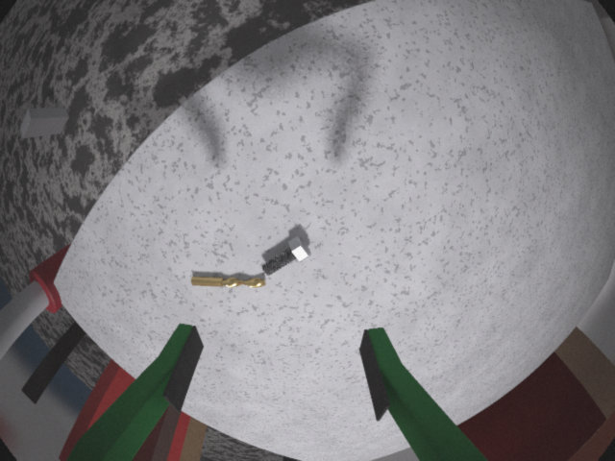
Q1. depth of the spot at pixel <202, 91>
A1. about 0.151 m

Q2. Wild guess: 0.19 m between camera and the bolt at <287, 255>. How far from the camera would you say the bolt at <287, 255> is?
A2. about 0.193 m

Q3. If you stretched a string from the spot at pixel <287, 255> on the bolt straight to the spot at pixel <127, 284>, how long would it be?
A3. about 0.206 m

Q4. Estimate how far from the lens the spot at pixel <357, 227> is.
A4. about 0.201 m

